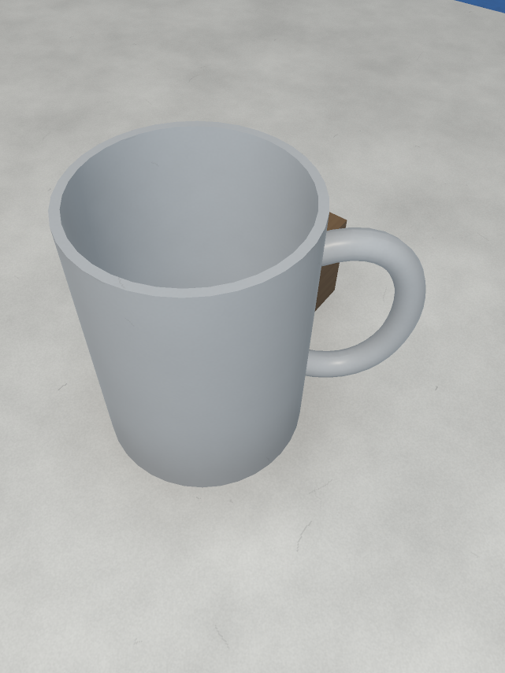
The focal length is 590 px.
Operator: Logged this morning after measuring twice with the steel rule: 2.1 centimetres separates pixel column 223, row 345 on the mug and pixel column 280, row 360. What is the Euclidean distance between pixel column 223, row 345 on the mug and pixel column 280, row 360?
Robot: 2.1 centimetres
